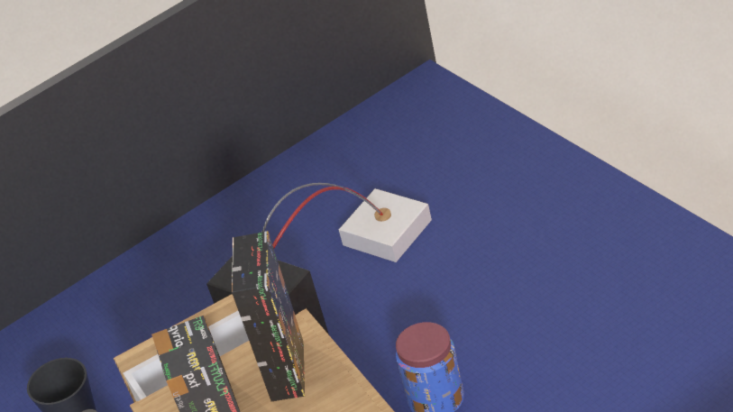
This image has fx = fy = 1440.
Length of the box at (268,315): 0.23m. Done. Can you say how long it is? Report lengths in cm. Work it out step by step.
Physical size ≈ 23.0 cm (your figure)
There's nothing to calculate: the length is 23.0 cm.
